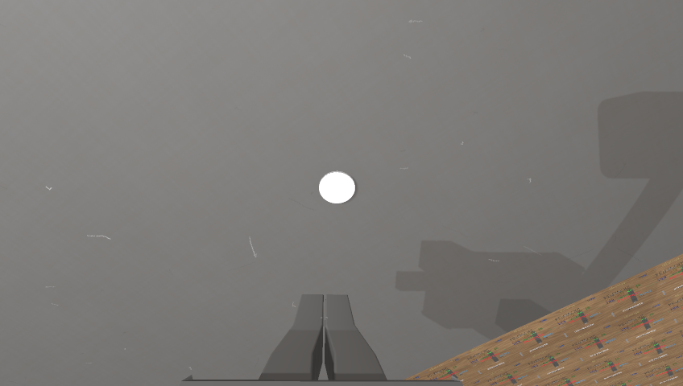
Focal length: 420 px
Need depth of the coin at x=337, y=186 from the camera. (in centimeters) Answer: 25.7
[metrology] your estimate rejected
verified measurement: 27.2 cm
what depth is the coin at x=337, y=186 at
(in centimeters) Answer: 27.2
